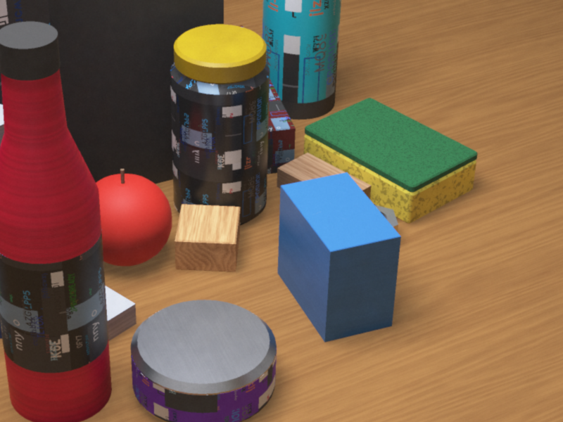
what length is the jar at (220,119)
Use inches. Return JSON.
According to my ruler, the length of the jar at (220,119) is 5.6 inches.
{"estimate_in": 5.6}

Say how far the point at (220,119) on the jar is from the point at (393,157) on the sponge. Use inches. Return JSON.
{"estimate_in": 6.7}

